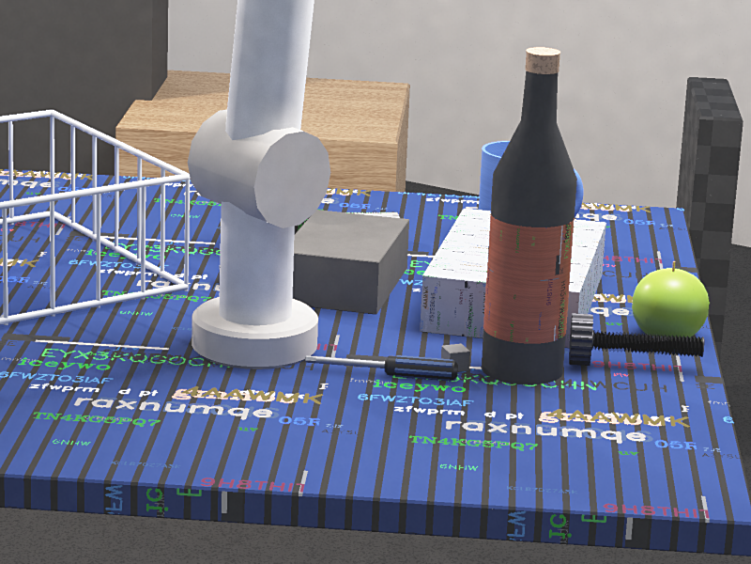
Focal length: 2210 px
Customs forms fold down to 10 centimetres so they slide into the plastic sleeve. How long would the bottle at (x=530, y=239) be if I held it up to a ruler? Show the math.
Depth ≈ 197.7 cm
Edge pixels: (520, 384), (543, 48)
Apparent size = √((543 − 520)² + (384 − 48)²) = 337 px
Actual size = depth × apparent size / focal length = 197.7 × 337 / 2210 = 30.1 cm
